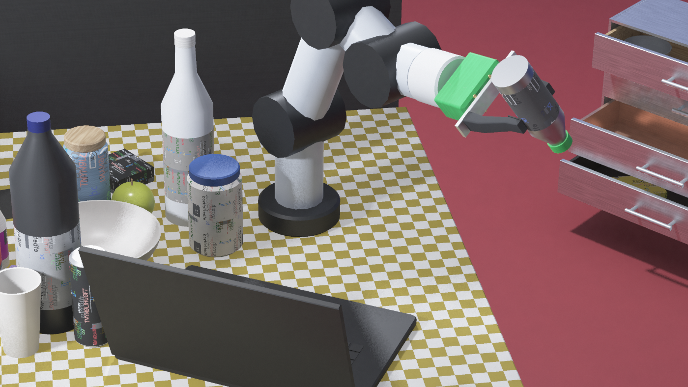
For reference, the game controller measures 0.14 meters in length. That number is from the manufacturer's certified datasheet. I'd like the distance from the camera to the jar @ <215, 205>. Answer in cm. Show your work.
Physical span ≈ 14.9 cm
Opposite edges: (214, 154), (216, 256)
Apparent span = √((216 − 214)² + (256 − 154)²) = 102 px
Focal length ≈ 1850 px
Distance from the camera = focal length × physical span ÷ apparent span = 1850 × 14.9 ÷ 102 = 270.2 cm
